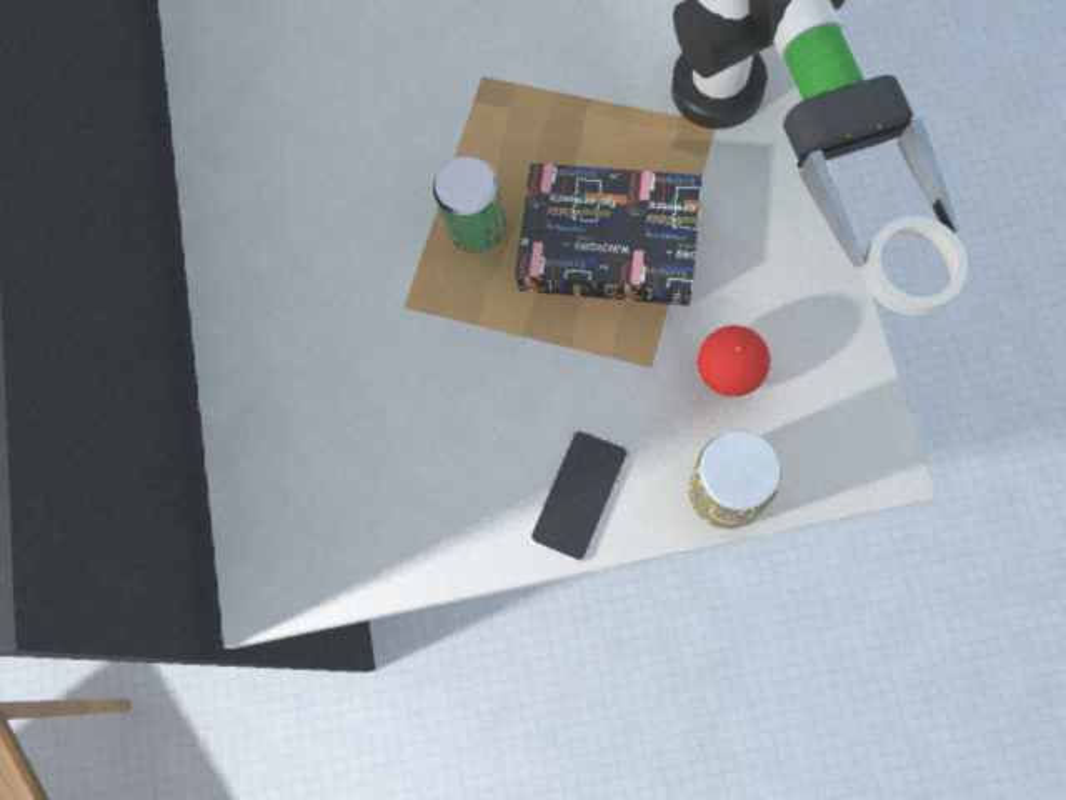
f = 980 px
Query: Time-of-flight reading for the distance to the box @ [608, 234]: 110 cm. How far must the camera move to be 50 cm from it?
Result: 60 cm
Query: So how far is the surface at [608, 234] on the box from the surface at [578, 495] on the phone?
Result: About 29.5 cm
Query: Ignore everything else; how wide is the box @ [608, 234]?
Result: About 19.5 cm
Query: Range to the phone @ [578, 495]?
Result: About 106.4 cm
